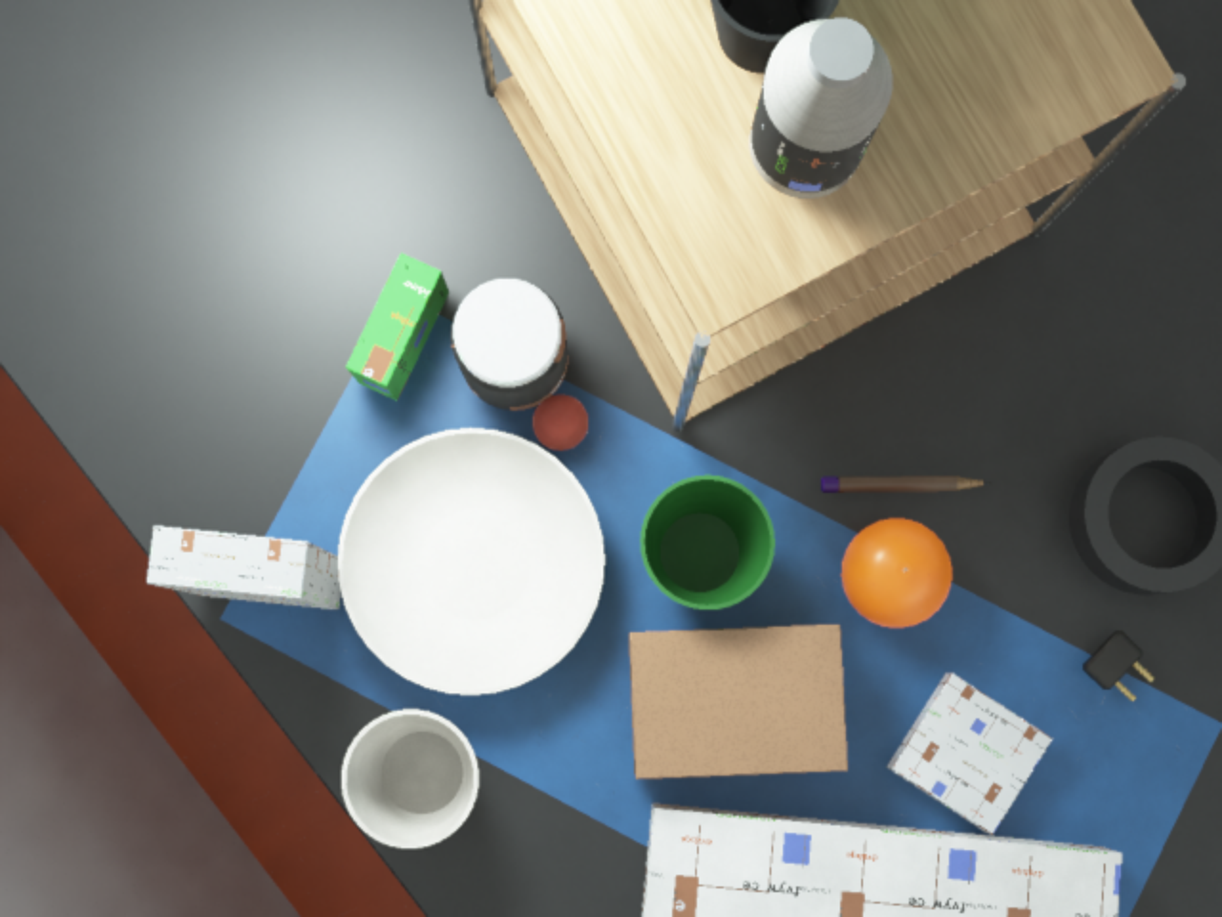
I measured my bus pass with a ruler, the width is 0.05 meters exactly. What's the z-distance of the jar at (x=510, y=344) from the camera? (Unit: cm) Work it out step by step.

Physical size ≈ 7.7 cm
Endpoints: (460, 369), (562, 318)
Size in the image = √((562 - 460)² + (369 - 318)²) = 114 px
Focal length ≈ 2030 px
Distance = focal length × physical size / size in the image = 2030 × 7.7 / 114 = 137.1 cm
